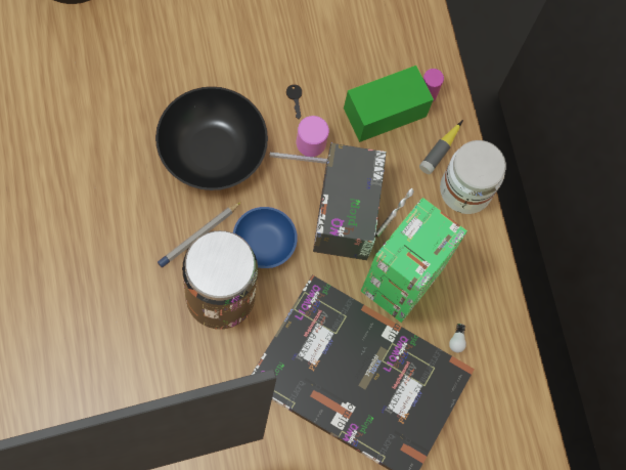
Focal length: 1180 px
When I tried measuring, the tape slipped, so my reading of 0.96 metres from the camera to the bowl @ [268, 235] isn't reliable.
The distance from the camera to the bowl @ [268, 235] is 1.49 metres.
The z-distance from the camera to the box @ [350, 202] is 1.43 metres.
